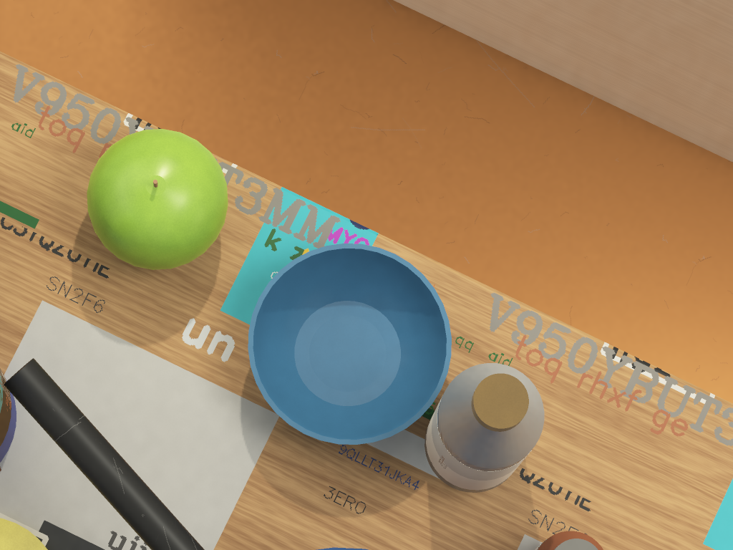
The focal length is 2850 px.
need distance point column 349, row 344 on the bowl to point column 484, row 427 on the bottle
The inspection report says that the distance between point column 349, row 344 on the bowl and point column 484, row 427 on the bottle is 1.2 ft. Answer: I get 1.2 ft.
